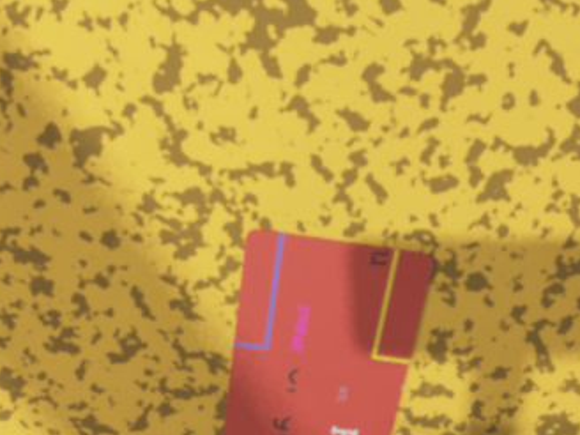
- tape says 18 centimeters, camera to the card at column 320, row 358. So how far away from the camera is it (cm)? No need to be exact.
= 18
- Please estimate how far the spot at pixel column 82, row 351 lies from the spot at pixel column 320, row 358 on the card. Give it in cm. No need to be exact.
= 8
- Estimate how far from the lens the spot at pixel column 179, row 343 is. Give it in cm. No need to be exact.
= 18
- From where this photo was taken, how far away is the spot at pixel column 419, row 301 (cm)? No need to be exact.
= 17
